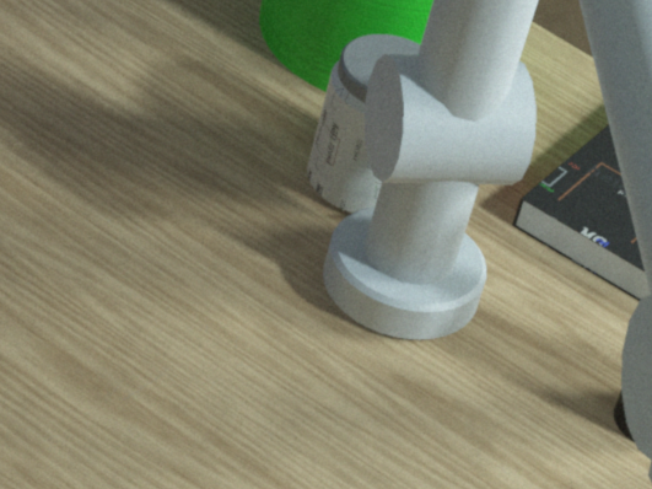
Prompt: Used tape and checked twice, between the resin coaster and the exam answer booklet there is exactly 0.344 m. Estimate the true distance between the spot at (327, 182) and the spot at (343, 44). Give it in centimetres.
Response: 14

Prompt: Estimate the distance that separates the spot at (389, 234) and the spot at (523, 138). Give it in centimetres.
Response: 13

